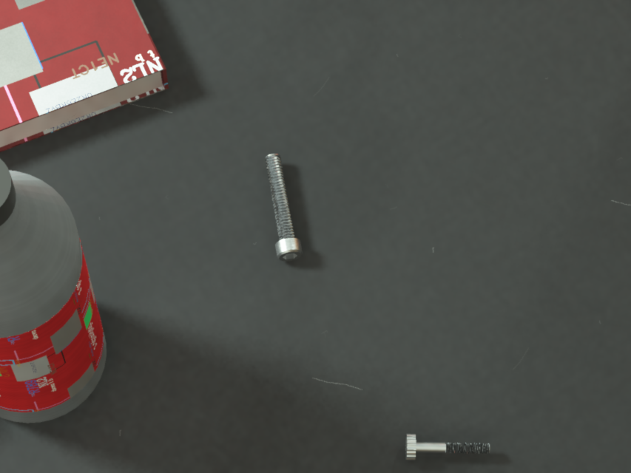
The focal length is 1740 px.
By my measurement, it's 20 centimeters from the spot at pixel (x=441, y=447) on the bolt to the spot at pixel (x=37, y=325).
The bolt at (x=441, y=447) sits 79.7 centimeters from the camera.
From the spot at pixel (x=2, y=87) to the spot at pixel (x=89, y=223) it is 8.1 centimeters.
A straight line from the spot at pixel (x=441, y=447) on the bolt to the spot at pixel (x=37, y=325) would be 20 centimeters long.
